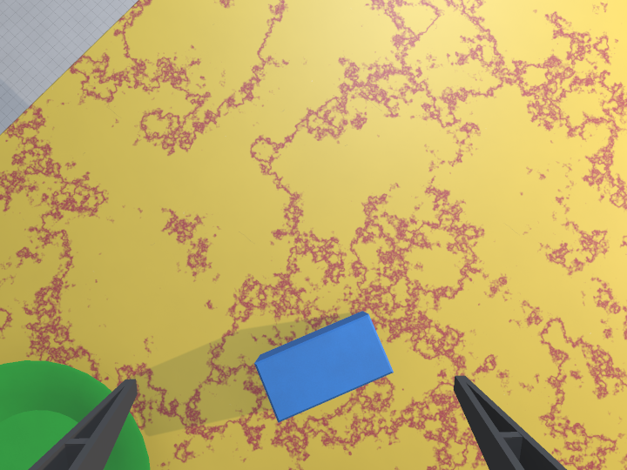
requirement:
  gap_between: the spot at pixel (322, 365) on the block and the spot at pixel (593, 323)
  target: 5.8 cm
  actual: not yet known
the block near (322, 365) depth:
34.9 cm
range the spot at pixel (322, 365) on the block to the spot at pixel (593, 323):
22.3 cm
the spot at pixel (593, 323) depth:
39.9 cm
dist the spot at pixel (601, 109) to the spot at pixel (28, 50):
114.5 cm
